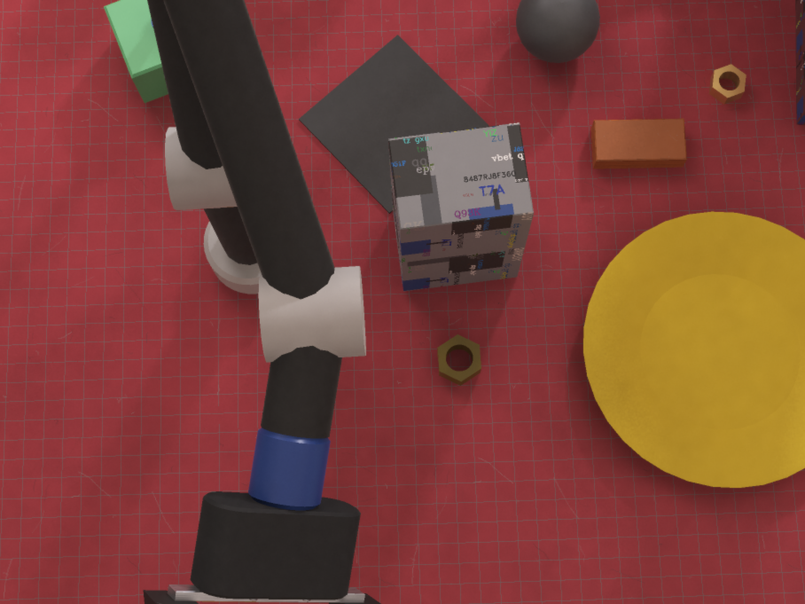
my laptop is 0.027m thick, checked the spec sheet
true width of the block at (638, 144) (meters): 0.038
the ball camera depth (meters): 1.025
